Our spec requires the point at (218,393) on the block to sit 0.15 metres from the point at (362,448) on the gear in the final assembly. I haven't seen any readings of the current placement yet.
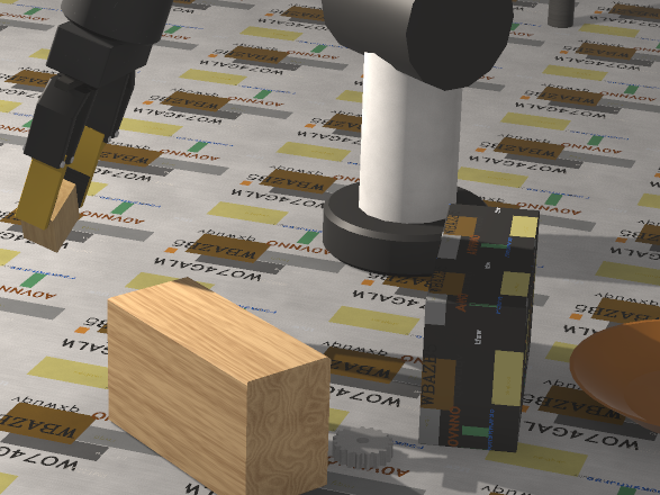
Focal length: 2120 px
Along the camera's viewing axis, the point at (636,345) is 1.5 metres out.
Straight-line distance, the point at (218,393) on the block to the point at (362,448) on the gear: 0.12 metres.
